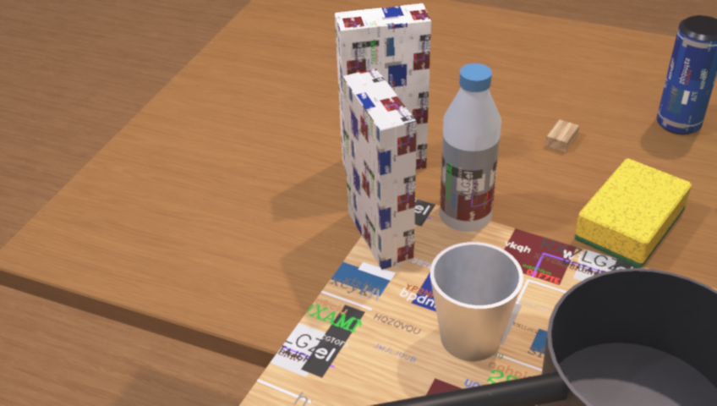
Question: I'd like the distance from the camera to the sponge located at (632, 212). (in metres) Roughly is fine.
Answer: 0.87 metres

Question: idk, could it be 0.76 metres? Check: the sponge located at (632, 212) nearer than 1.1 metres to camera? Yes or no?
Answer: Yes

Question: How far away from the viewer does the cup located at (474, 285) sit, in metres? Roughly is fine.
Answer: 0.8 metres

